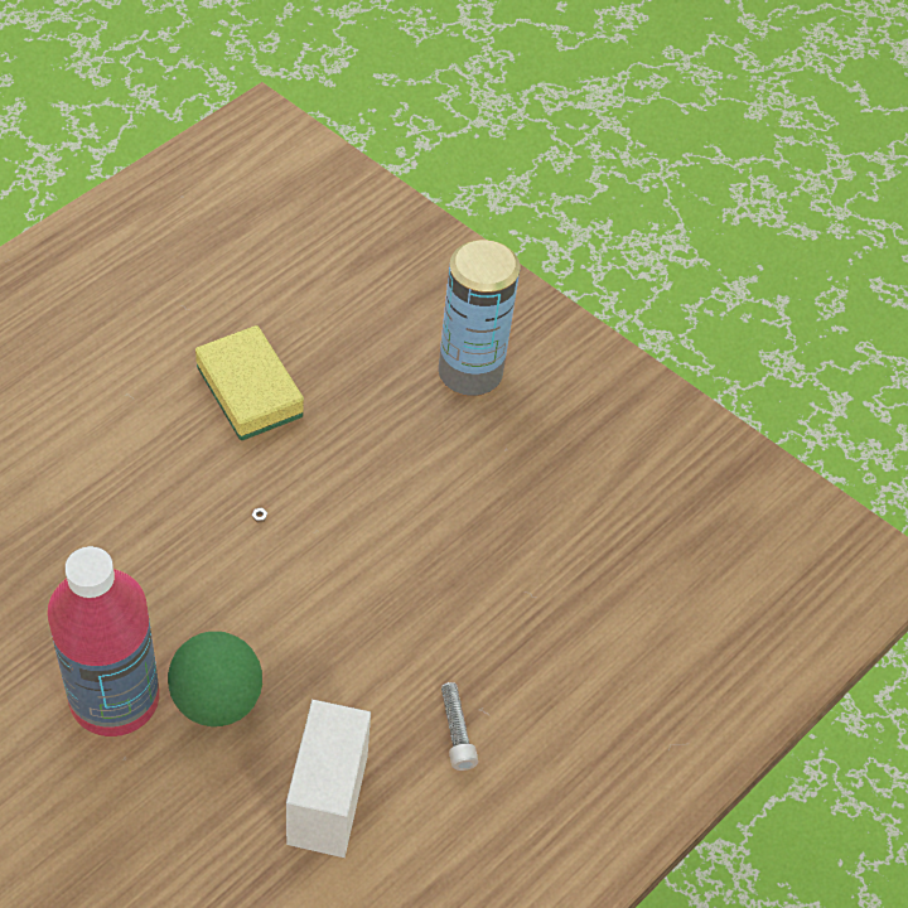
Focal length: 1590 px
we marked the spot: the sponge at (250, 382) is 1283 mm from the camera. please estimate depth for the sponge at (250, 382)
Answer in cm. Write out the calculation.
Depth = 128.3 cm (as stated)
So the depth is 128.3 cm.
